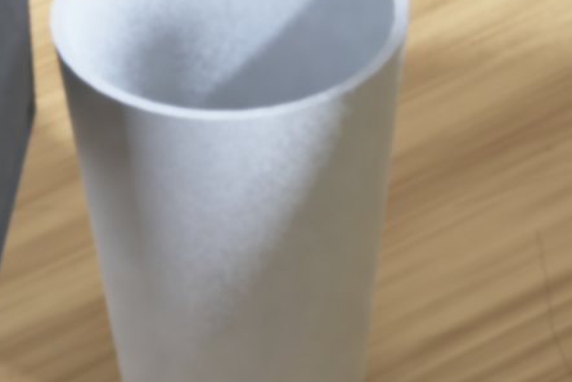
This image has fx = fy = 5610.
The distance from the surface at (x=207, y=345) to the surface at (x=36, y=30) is 0.19 m.
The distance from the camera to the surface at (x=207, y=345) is 1.31 m.
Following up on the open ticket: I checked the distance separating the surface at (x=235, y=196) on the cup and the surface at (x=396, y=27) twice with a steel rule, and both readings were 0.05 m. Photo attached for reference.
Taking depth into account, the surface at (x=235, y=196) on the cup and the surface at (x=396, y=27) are 0.05 m apart.
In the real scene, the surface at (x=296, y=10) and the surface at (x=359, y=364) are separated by 0.08 m, point to point.
